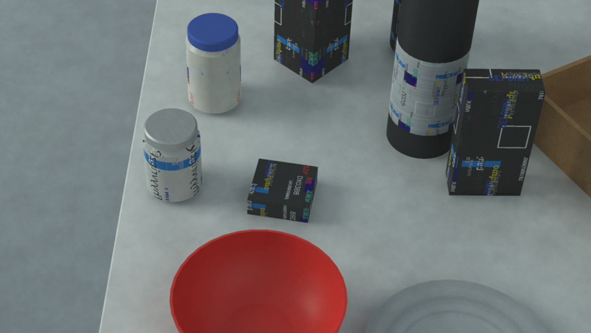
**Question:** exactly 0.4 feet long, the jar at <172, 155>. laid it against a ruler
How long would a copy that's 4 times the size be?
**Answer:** 1.6 feet.

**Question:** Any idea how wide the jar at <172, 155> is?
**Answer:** 0.2 feet.

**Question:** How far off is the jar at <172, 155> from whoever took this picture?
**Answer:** 4.5 feet.

